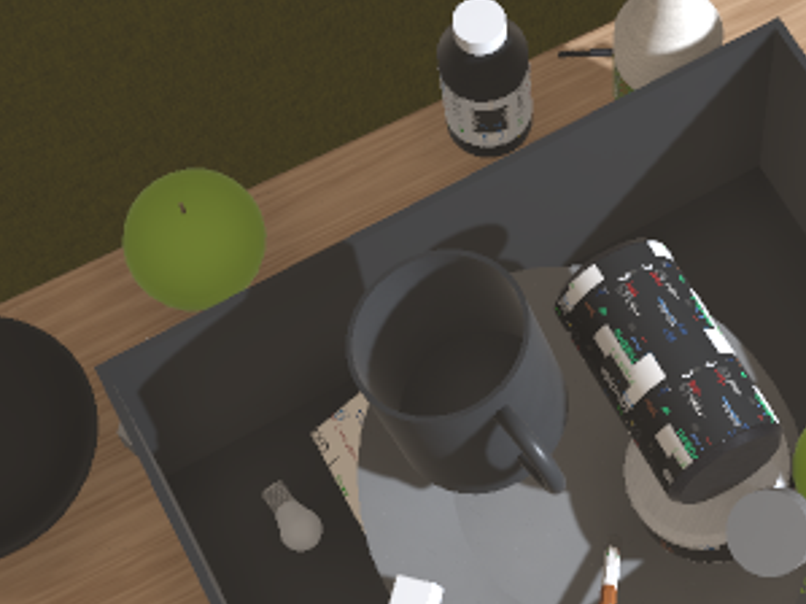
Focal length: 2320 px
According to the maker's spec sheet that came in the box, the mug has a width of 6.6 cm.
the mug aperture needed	6.6 cm
